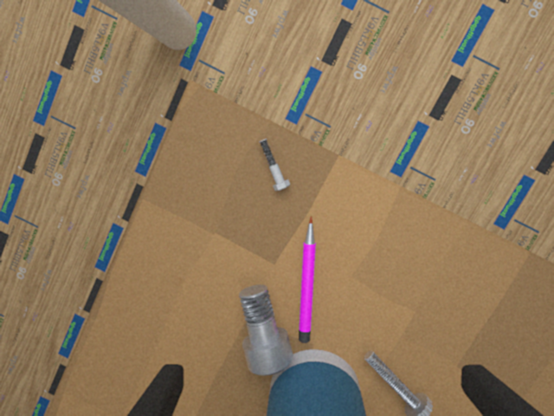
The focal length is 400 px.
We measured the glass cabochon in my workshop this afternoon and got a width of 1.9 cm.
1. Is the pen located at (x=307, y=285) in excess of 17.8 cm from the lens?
yes
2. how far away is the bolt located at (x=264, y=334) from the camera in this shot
25.5 cm
